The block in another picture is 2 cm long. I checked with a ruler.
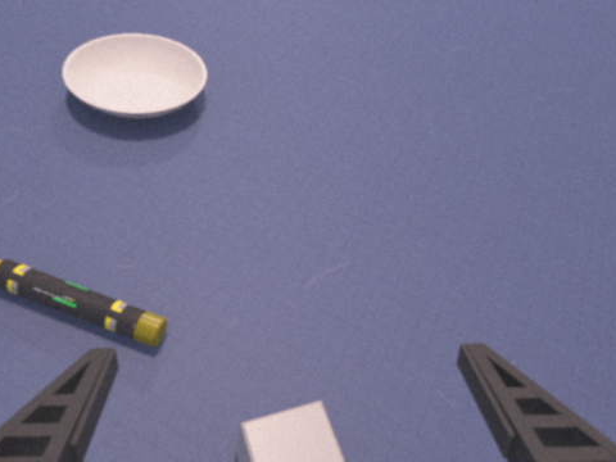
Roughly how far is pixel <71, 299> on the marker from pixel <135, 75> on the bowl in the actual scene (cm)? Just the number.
25
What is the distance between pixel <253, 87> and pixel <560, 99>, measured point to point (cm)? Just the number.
33
